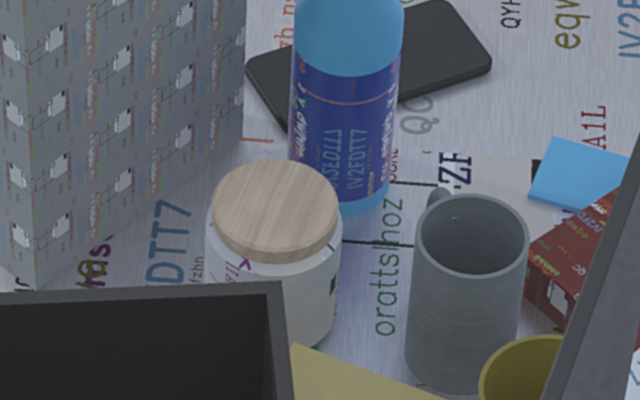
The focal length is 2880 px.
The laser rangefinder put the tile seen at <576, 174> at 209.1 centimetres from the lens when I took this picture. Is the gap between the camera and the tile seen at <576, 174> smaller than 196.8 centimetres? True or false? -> False
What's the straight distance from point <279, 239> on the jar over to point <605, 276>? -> 60.6 centimetres
